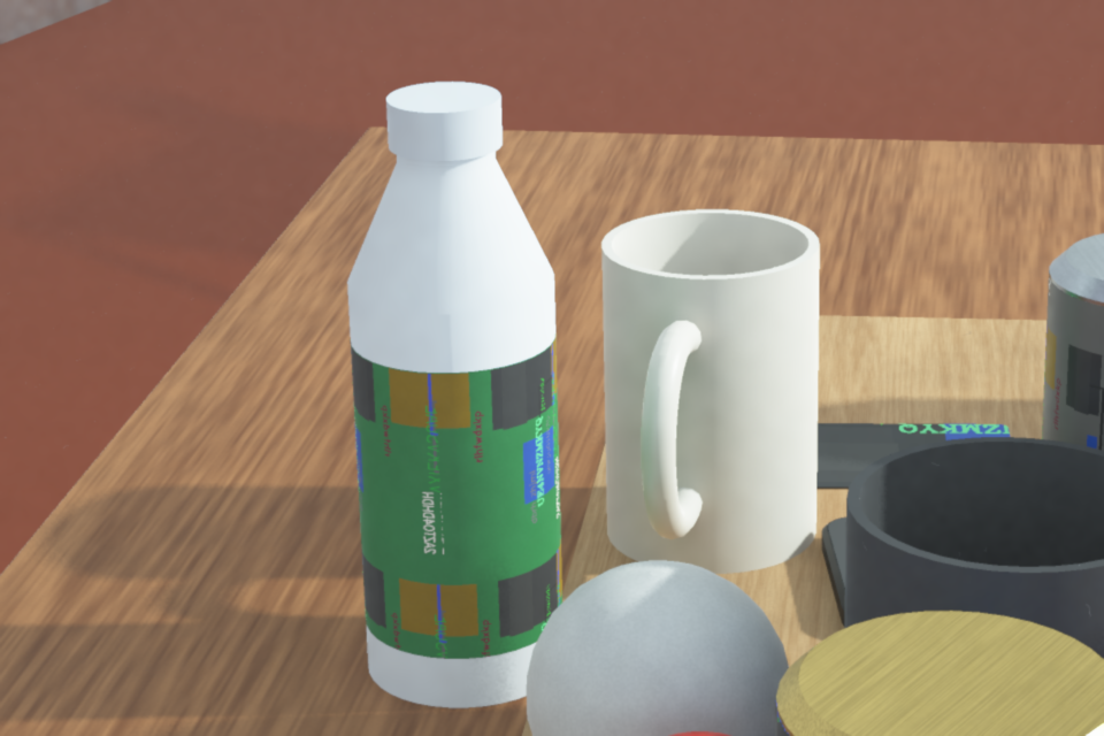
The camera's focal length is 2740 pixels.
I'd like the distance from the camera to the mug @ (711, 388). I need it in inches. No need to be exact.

32

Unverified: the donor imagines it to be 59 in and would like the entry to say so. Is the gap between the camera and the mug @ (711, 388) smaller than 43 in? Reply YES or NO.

YES.

